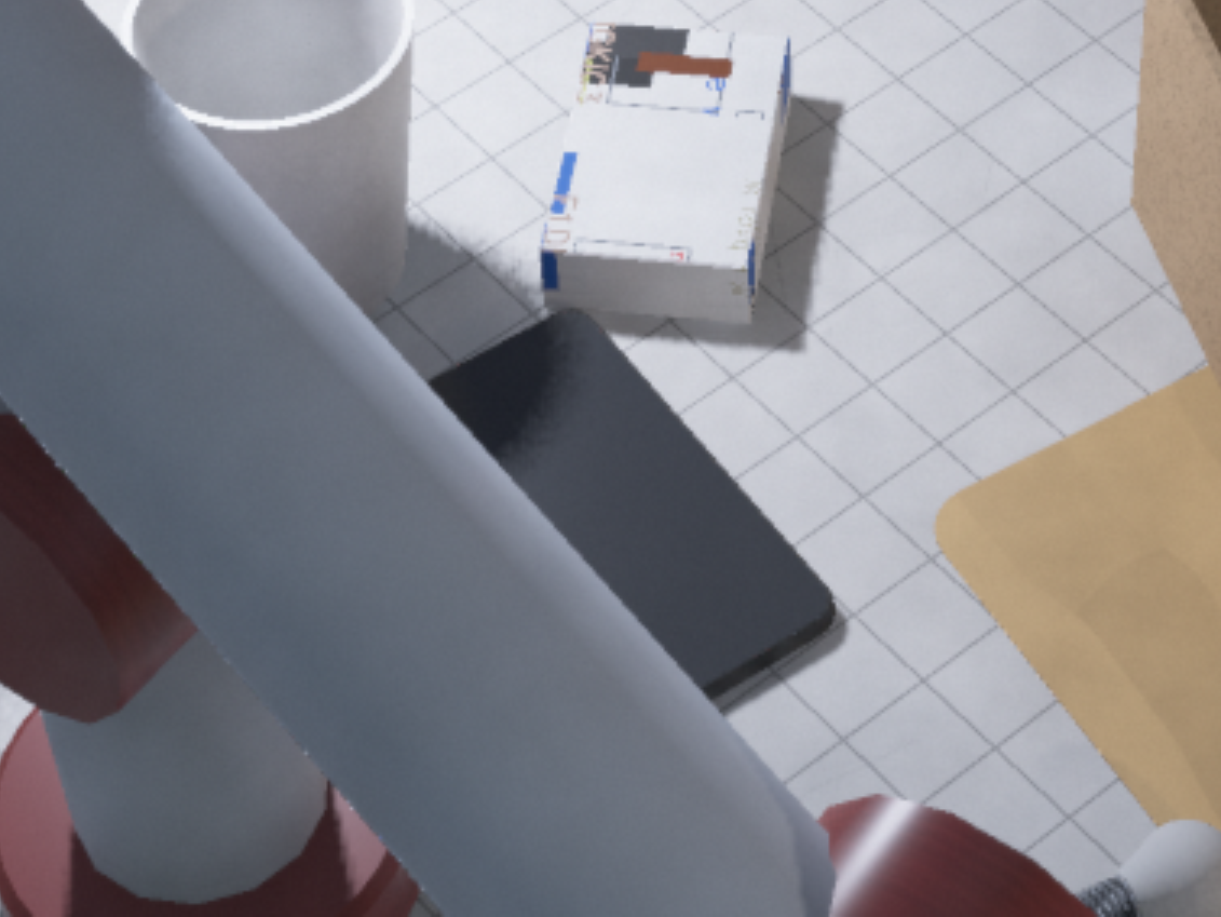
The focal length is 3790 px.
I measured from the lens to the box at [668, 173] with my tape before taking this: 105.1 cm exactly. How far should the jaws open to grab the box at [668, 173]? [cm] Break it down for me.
Distance from the camera ≈ 105.1 cm (as stated)
Endpoints: (563, 152), (773, 190)
Span in the image = sqrt((773 - 563)^2 + (190 - 152)^2) = 213 px
Physical span = distance from the camera * span in the image / focal length = 105.1 * 213 / 3790 = 5.9 cm
